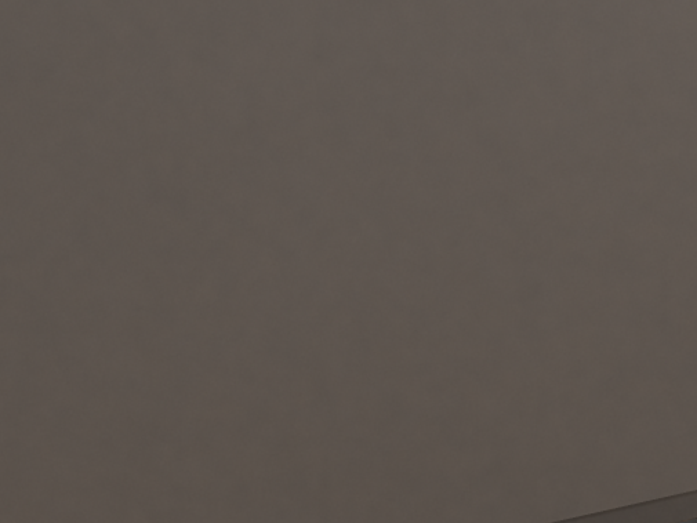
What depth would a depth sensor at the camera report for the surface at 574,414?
536 millimetres or so.
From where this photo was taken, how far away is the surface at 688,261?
It's 535 millimetres away.
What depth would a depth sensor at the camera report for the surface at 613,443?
About 545 millimetres.
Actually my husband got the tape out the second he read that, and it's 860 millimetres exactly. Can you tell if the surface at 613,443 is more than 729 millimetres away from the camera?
yep
